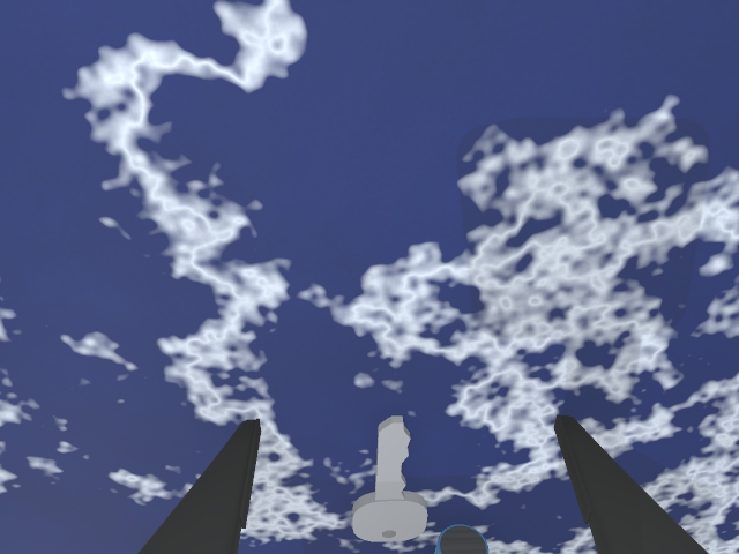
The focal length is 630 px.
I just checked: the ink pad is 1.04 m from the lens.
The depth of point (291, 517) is 0.17 m.
